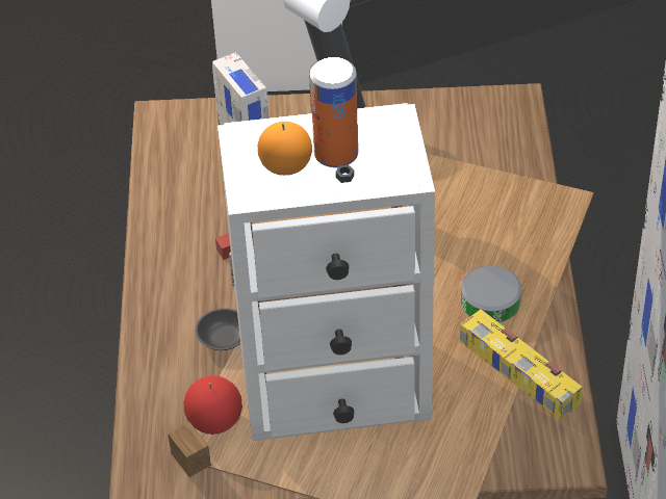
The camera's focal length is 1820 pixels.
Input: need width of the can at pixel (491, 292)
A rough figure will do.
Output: about 8 cm
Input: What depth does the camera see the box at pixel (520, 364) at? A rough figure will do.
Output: about 245 cm
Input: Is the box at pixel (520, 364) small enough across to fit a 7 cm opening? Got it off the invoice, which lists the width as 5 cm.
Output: yes
